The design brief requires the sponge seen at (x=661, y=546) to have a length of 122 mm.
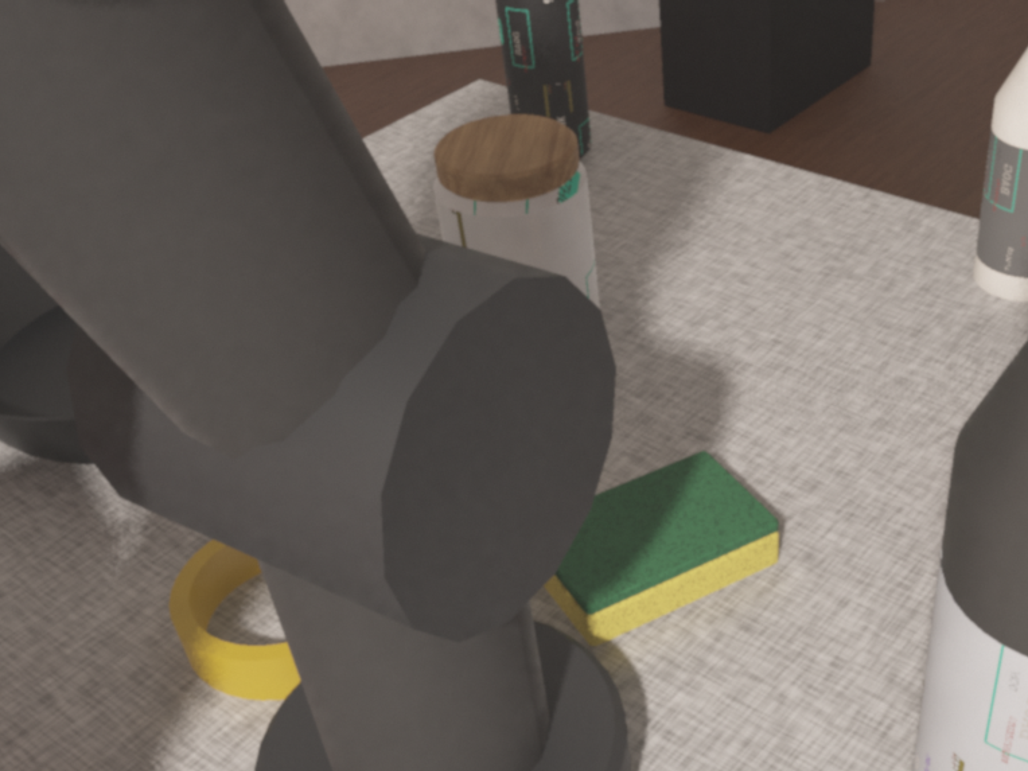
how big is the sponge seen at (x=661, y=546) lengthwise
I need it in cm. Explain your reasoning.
Distance ≈ 55.4 cm
Edges: (549, 591), (754, 497)
Apparent size = √((754 − 549)² + (591 − 497)²) = 226 px
Focal length ≈ 1280 px
Real size = distance × apparent size ÷ focal length = 55.4 × 226 ÷ 1280 = 9.8 cm
